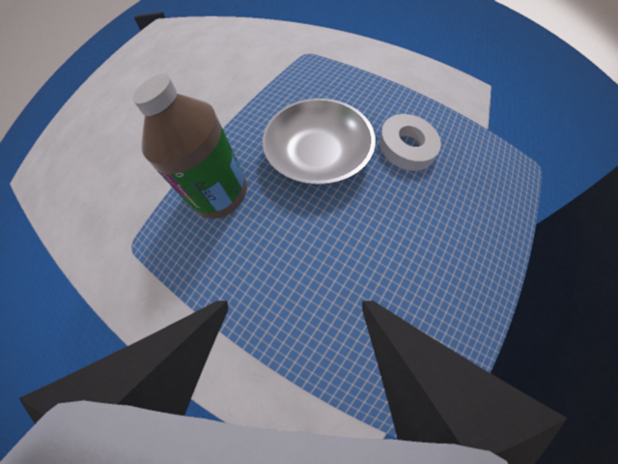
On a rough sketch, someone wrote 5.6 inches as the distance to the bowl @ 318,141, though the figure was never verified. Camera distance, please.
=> approx. 11.7 inches
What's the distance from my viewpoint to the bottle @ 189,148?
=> approx. 6.9 inches
